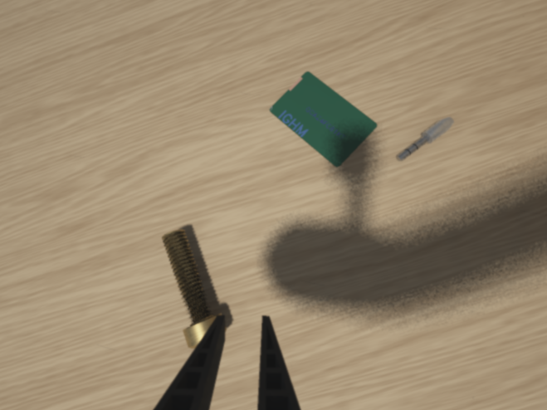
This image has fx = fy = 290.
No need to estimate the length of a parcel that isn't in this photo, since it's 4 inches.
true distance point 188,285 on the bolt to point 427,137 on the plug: 9 inches
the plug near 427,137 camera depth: 10 inches
